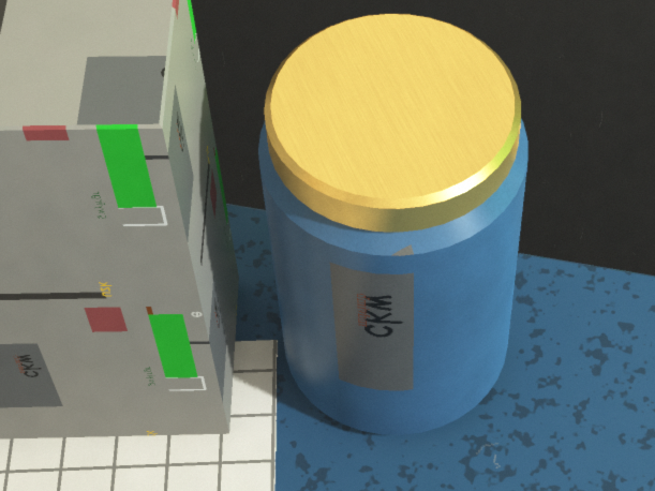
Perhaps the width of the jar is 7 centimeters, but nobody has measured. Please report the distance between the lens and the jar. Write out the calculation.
Actual size ≈ 7.7 cm
Opposite edges: (271, 241), (522, 206)
Size in the image = √((522 − 271)² + (241 − 206)²) = 253 px
Focal length ≈ 1410 px
Depth = focal length × actual size / size in the image = 1410 × 7.7 / 253 = 42.9 cm
